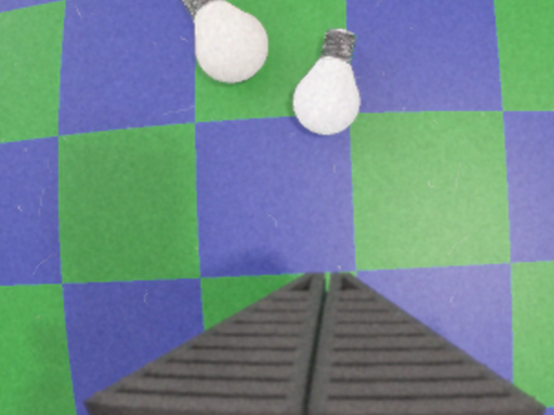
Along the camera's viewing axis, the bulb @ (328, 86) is 200 mm out.
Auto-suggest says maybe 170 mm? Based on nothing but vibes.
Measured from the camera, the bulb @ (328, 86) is 200 mm away.
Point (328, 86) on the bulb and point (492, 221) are 80 mm apart.
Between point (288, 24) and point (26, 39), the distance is 114 mm.
